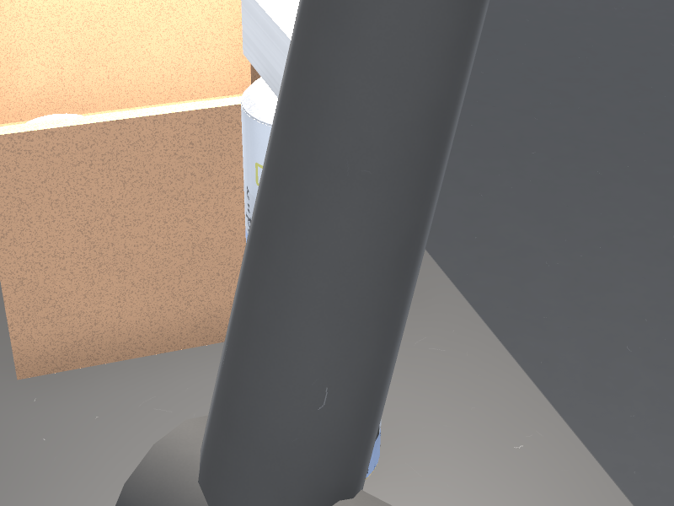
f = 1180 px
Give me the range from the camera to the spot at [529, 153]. around 3.056 meters
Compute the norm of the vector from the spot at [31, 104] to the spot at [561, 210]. around 1.94 meters
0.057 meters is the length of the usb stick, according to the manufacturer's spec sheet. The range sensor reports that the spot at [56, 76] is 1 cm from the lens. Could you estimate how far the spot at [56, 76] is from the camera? 1 cm can't be right. It looks like about 1.036 meters.
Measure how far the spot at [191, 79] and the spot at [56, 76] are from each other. around 0.121 meters
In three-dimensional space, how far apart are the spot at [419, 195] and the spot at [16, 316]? around 0.426 meters
